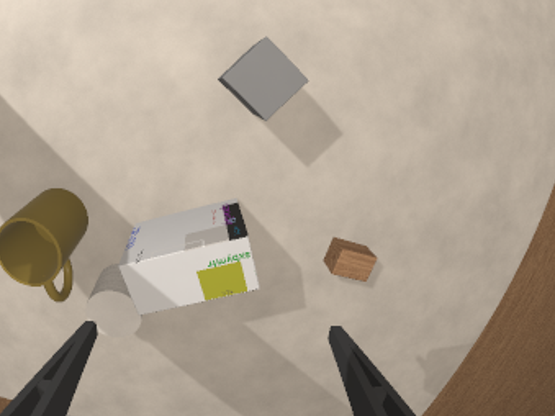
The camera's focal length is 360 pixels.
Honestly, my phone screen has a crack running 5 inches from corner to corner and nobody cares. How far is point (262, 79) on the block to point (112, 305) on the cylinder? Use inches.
10 inches
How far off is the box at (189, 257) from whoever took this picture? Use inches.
11 inches
